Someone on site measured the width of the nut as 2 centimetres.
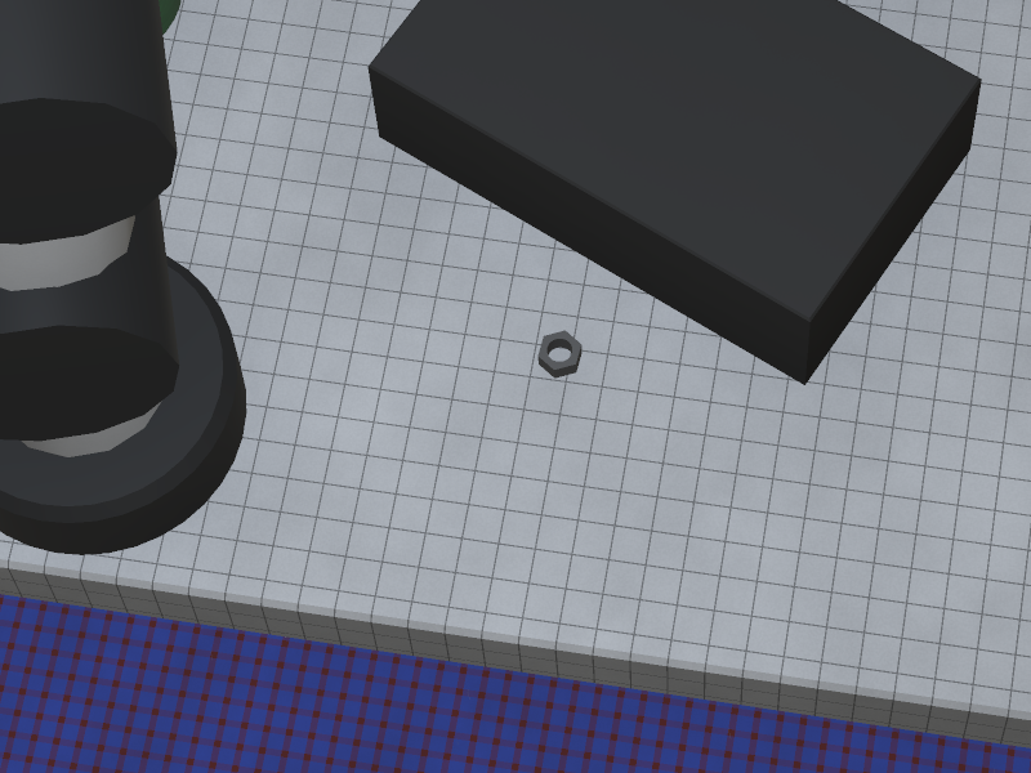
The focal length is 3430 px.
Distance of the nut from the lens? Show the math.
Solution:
Actual size = 2.0 cm (given)
Edge pixels: (539, 359), (580, 349)
Size in the image = √((580 − 539)² + (359 − 349)²) = 42 px
Depth = focal length × actual size ÷ size in the image = 3430 × 2.0 ÷ 42 = 163.3 cm
